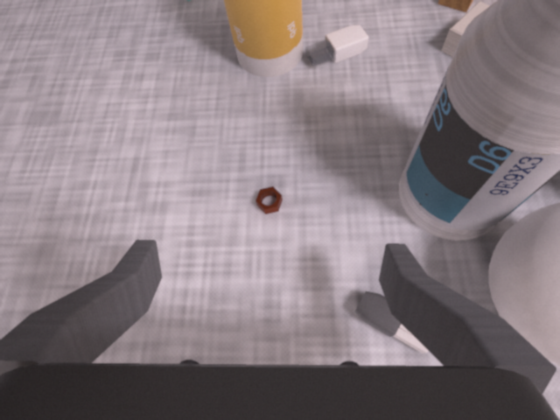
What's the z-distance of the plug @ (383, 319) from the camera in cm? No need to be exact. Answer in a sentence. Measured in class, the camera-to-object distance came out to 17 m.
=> It looks closer to 17 cm, so I'd double-check that 17 m.
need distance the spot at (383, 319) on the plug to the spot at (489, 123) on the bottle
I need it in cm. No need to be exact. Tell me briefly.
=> Estimated: 9 cm.
